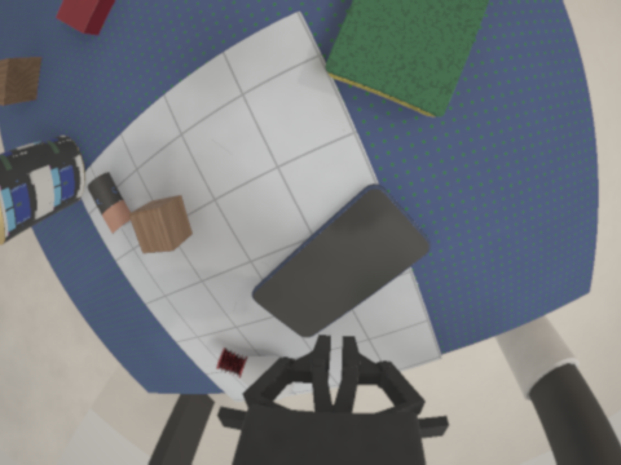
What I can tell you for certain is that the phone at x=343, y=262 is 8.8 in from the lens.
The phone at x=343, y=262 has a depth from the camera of 8.8 in.
